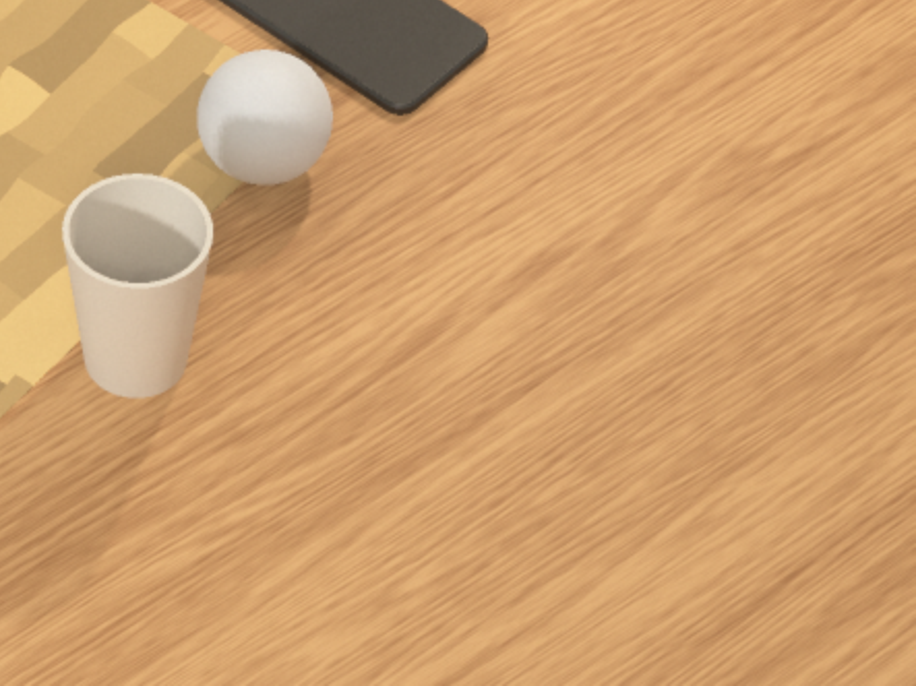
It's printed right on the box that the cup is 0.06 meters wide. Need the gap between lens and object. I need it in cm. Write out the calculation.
Actual span = 6.0 cm (given)
Opposite edges: (68, 271), (200, 298)
Span in pixels = sqrt((200 - 68)^2 + (298 - 271)^2) = 135 px
Focal length ≈ 5630 px
Distance from the camera = focal length * actual span / span in pixels = 5630 * 6.0 / 135 = 250.2 cm
